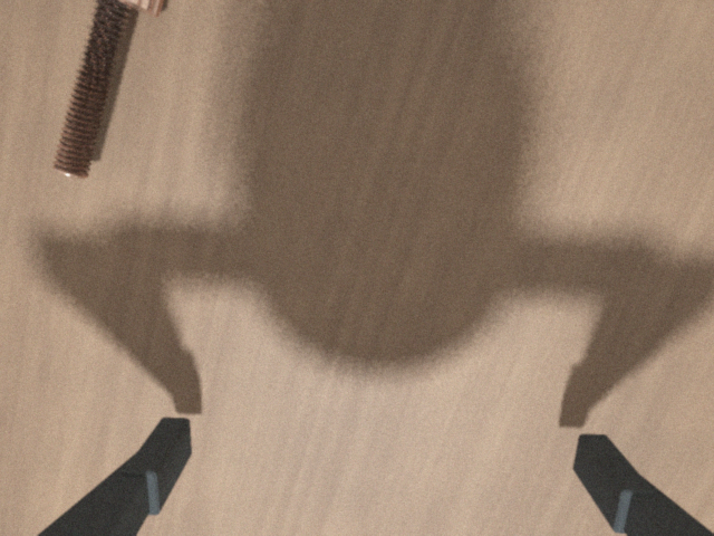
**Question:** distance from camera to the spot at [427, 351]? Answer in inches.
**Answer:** 5.4

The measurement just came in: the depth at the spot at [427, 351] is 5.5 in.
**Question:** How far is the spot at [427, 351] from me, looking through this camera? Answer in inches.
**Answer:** 5.5

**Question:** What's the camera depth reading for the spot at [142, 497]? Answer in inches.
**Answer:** 4.2

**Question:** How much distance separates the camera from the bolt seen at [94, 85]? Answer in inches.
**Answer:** 4.3

